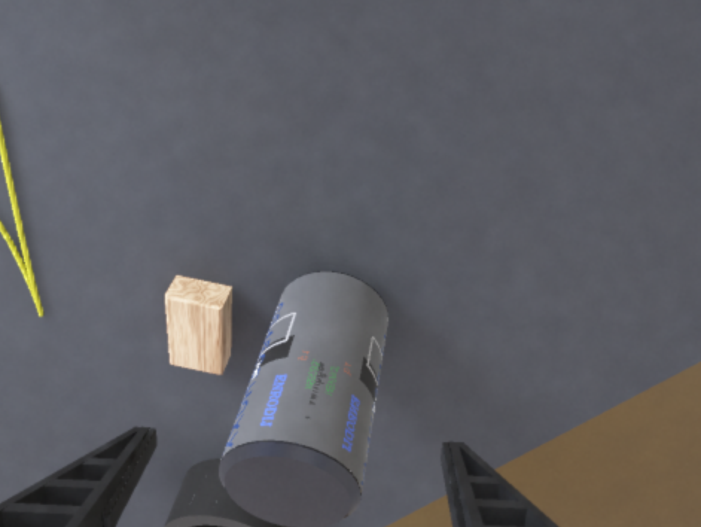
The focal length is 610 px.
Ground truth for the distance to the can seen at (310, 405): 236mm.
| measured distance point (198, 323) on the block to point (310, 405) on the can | 103mm. |
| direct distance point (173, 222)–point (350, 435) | 137mm. |
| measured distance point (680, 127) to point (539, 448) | 1182mm. |
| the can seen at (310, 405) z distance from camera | 236mm. |
